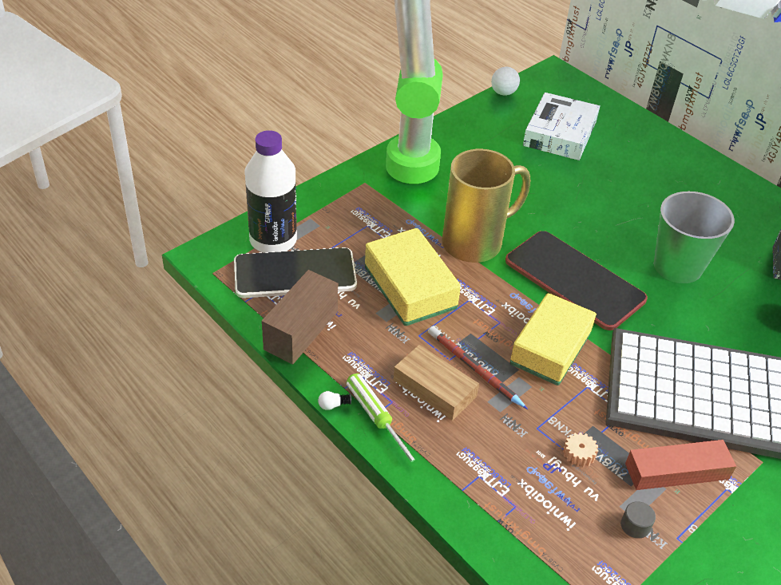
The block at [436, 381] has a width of 4.8 centimetres.
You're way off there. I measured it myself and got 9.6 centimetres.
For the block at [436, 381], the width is 9.6 centimetres.
